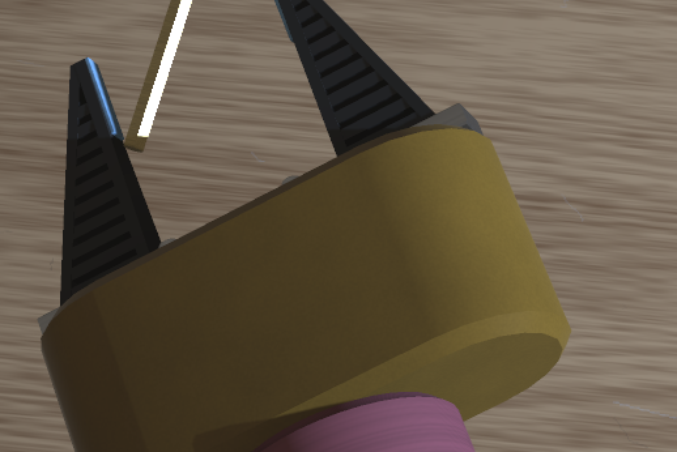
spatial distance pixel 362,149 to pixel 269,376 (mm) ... 58
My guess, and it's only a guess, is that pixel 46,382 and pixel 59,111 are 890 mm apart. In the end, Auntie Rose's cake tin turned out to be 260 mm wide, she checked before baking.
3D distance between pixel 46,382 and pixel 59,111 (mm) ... 88
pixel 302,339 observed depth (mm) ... 641
